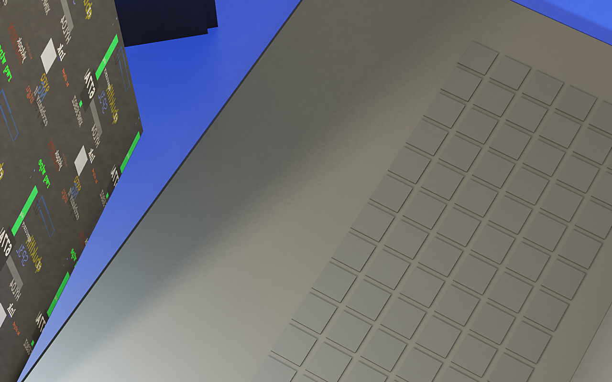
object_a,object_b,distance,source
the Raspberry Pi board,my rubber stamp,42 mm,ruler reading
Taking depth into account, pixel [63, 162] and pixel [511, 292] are 221 mm apart.
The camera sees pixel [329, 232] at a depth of 690 mm.
